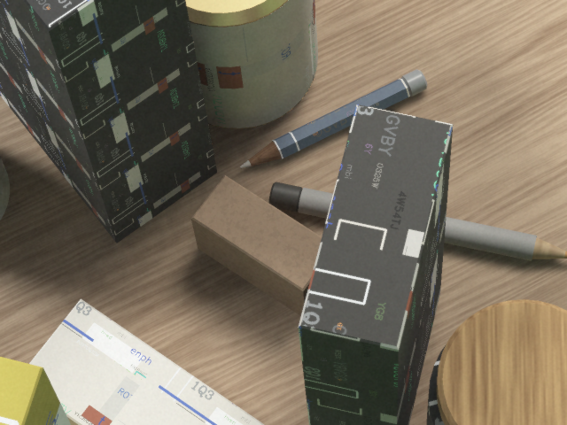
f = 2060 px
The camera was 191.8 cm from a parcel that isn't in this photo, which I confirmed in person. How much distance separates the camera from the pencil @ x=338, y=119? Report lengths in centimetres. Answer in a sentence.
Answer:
The camera is 94.7 cm from the pencil @ x=338, y=119.
